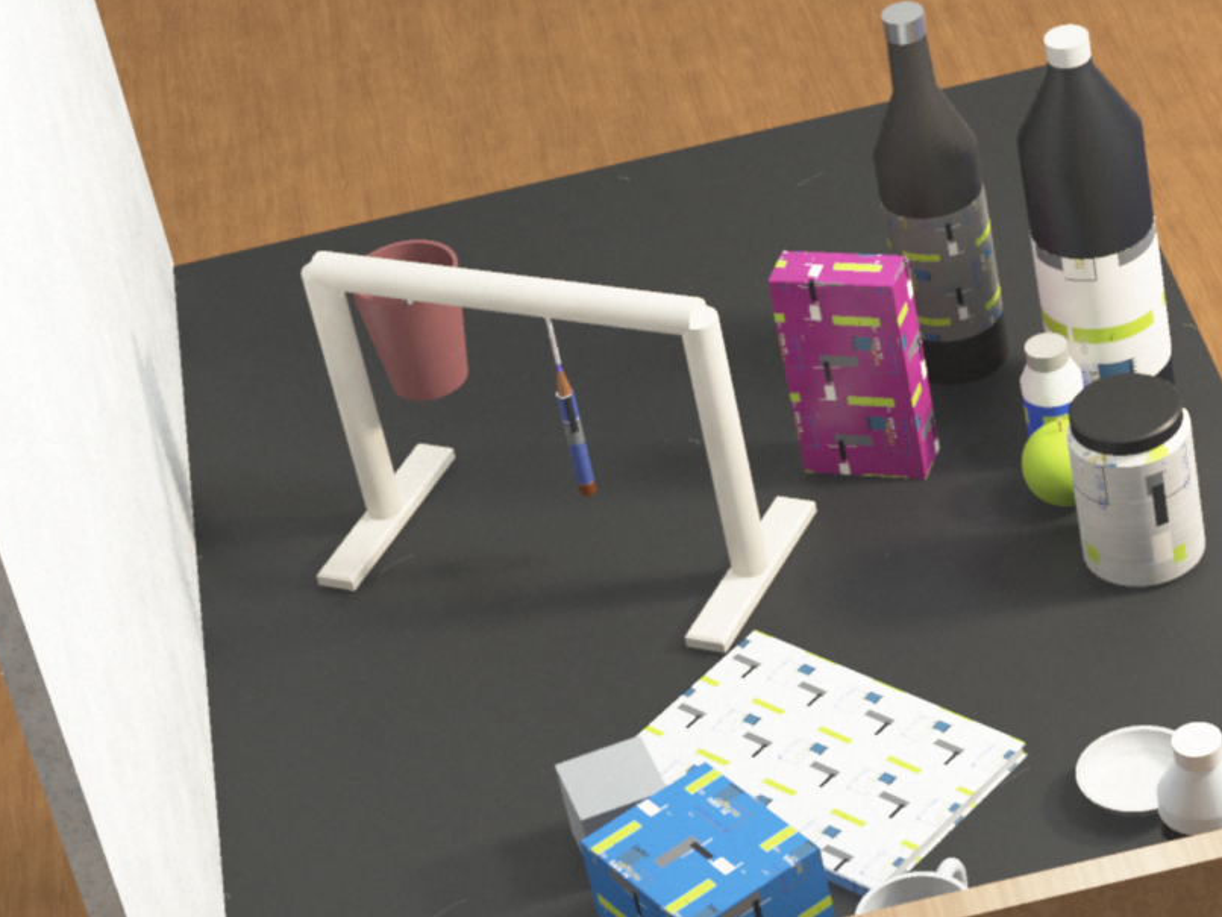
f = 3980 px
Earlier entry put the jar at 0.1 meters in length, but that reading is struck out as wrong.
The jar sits 2.66 meters from the camera.
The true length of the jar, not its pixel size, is 0.15 meters.
